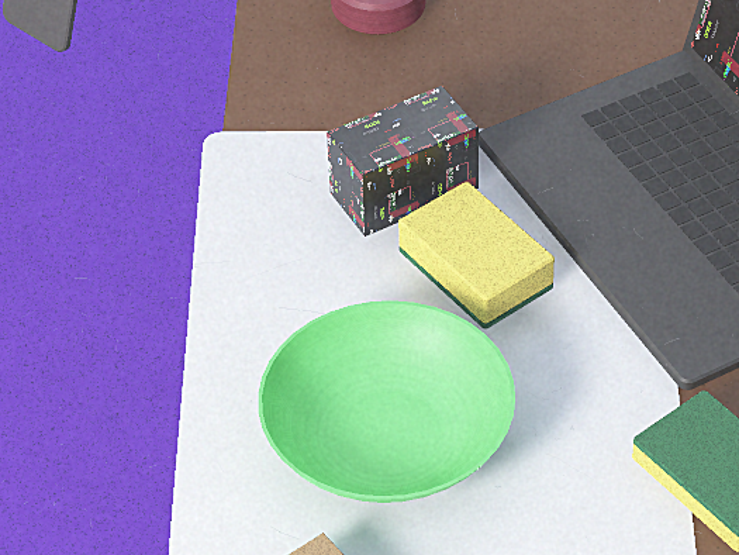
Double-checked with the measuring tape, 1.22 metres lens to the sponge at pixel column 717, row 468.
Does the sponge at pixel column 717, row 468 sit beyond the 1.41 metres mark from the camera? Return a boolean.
False
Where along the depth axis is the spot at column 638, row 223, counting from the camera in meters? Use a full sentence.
Relative to the camera, the spot at column 638, row 223 sits at a depth of 1.36 metres.
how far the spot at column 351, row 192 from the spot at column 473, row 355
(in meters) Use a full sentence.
A straight line from the spot at column 351, row 192 to the spot at column 473, row 355 would be 0.15 metres long.
